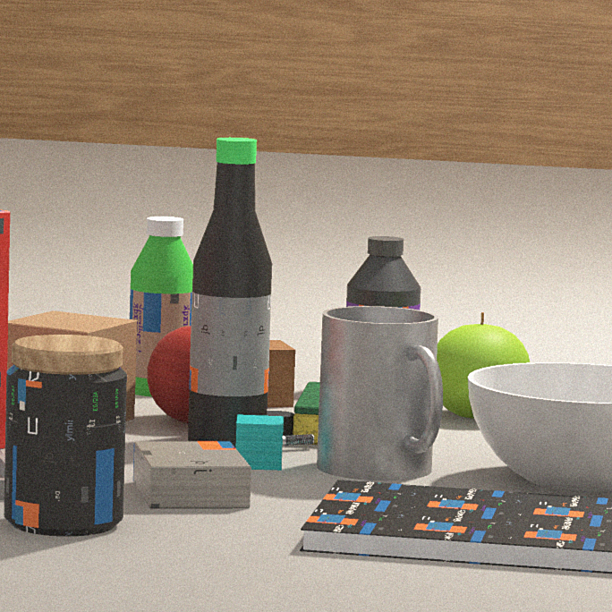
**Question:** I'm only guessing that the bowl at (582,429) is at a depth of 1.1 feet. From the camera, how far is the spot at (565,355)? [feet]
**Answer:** about 8.8 feet

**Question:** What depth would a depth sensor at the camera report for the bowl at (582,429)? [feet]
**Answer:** about 6.7 feet

